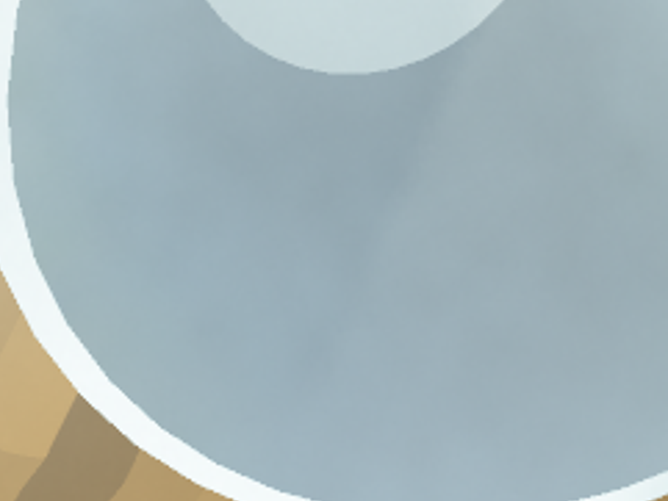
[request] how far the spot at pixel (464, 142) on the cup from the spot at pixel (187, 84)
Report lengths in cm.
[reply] About 3.9 cm
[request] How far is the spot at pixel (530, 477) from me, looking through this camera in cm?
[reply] About 11.6 cm
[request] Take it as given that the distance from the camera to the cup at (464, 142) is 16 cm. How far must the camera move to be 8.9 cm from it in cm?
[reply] 7.1 cm
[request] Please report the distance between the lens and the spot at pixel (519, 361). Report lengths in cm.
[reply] About 12.8 cm
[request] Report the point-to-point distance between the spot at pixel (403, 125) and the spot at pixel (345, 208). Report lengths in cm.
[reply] About 2.2 cm
